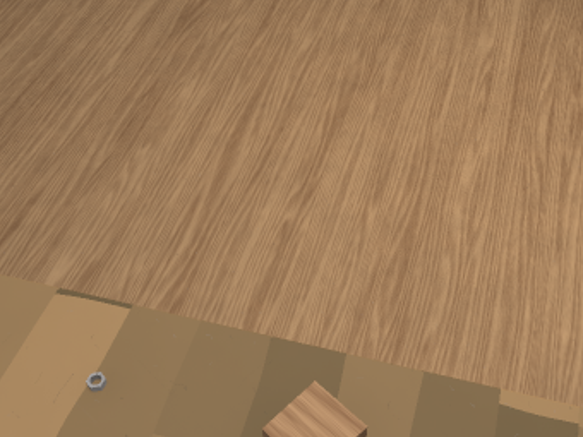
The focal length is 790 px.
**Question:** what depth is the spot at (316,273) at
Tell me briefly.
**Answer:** The range from the camera to the spot at (316,273) is 51.9 inches.

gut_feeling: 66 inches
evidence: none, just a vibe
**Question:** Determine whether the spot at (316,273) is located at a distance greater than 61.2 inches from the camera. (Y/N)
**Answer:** N.

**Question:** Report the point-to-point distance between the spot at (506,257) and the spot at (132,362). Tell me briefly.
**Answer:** The spot at (506,257) and the spot at (132,362) are 37.7 inches apart.

